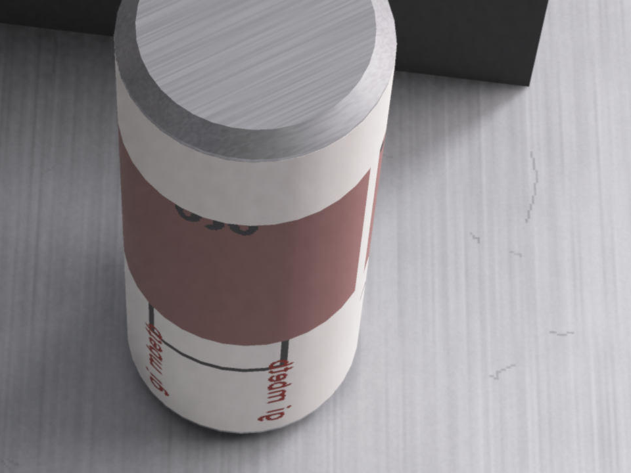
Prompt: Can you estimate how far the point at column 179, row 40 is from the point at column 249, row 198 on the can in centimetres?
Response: 3.2 cm.

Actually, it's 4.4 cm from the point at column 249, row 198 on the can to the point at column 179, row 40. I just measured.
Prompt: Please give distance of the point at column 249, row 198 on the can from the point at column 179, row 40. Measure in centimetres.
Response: 4.4 cm.

